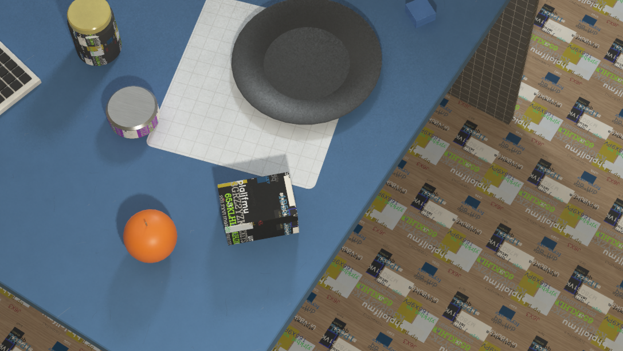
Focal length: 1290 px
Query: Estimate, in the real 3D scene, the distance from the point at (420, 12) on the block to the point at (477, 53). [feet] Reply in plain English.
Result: Roughly 1.6ft.
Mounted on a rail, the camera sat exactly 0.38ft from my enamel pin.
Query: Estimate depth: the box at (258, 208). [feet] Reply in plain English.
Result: Approximately 6.5ft.
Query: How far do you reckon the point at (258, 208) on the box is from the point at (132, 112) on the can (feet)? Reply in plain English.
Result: Around 0.9ft.
